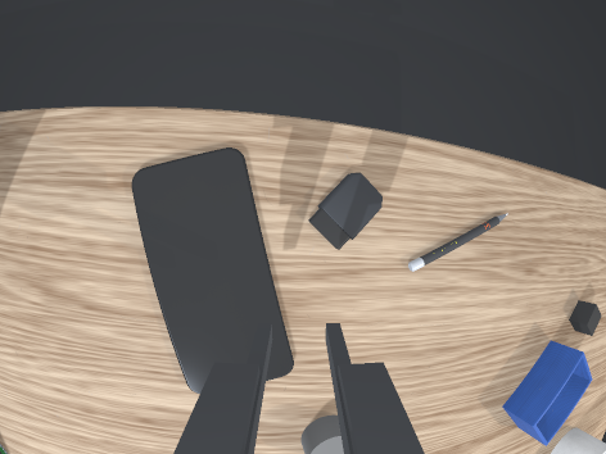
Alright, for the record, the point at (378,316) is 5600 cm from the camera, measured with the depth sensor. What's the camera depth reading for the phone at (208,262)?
Around 19.8 cm

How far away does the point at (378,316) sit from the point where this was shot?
I think there's been a mix-up: it looks like 23 cm, not 5600 cm.

